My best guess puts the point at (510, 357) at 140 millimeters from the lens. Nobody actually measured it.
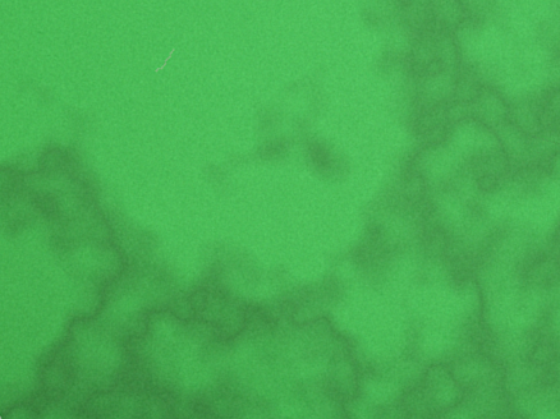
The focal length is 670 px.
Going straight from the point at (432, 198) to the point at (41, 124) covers 86 millimeters.
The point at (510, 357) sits 143 millimeters from the camera.
